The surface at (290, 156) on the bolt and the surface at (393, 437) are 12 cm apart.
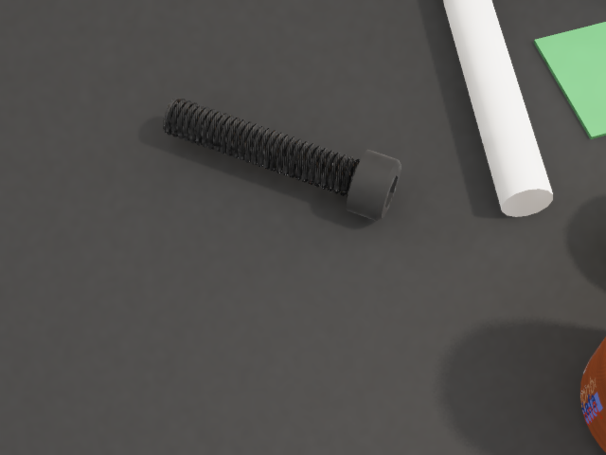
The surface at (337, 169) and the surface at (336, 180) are 0.5 cm apart.
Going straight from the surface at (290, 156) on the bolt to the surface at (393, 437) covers 12 cm.
